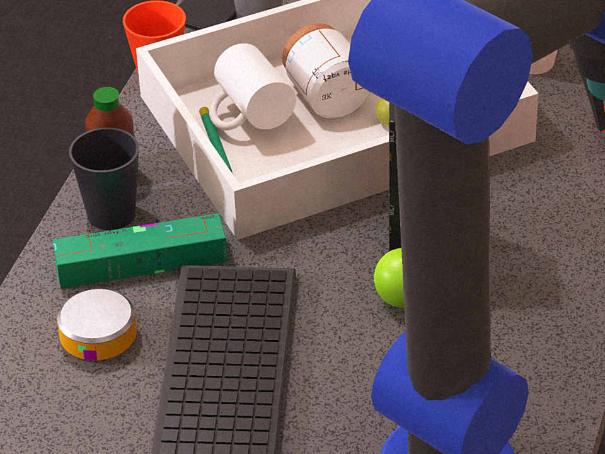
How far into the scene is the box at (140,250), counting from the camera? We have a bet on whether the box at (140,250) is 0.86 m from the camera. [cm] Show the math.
Actual span ≈ 19.2 cm
Endpoints: (56, 264), (225, 236)
Span in pixels = √((225 − 56)² + (264 − 236)²) = 171 px
Focal length ≈ 2110 px
Distance = focal length × actual span ÷ span in pixels = 2110 × 19.2 ÷ 171 = 236.9 cm
